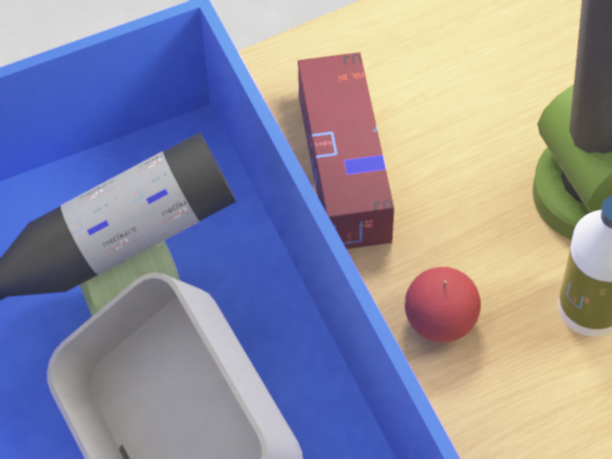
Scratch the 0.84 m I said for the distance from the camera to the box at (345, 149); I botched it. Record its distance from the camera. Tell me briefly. The box at (345, 149) is at a depth of 1.72 m.
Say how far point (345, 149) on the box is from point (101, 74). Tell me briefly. The vector from point (345, 149) on the box to point (101, 74) has a length of 0.26 m.
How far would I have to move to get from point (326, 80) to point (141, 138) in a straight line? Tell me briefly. Measured point to point, point (326, 80) and point (141, 138) are 0.22 m apart.
